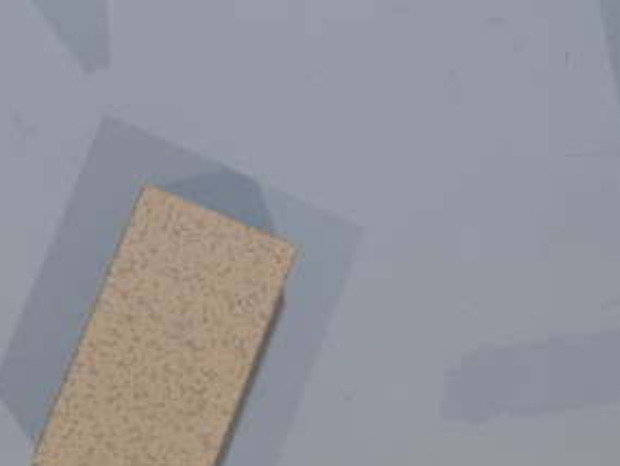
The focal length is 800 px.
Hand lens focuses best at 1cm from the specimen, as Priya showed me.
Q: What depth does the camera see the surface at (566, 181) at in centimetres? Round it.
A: approx. 32cm
